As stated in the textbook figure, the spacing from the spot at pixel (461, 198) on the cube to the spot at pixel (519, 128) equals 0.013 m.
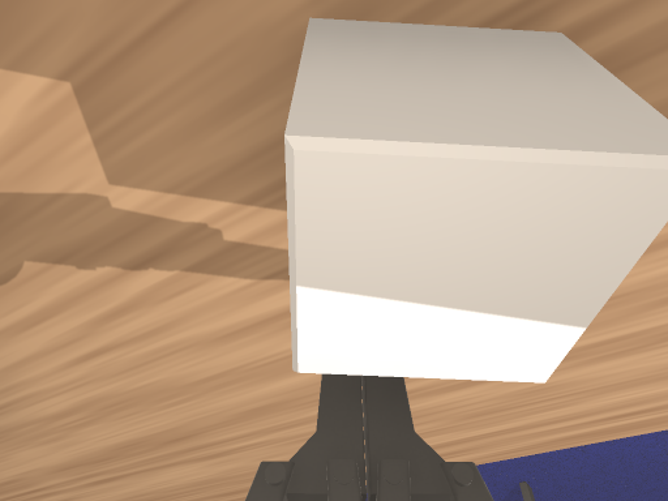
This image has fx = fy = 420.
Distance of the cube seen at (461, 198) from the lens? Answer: It's 0.06 m away.
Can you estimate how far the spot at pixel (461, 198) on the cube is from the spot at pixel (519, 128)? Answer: It comes to 0.013 m.
